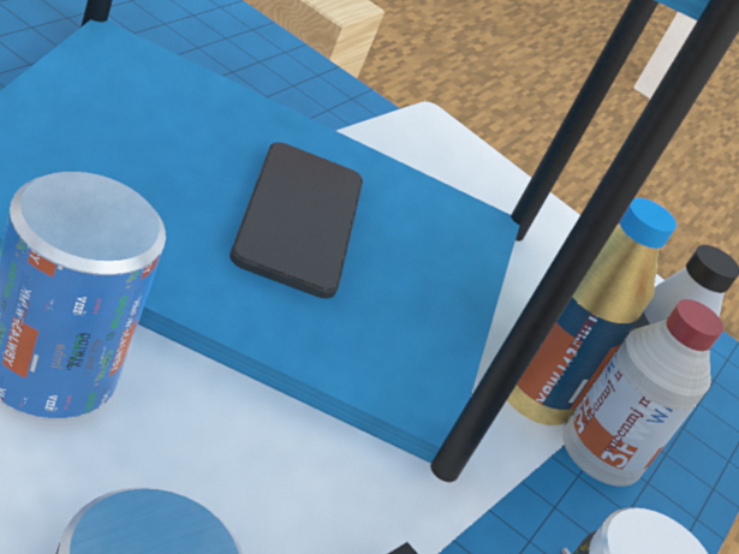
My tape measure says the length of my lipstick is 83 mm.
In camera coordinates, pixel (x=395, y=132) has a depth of 947 mm.
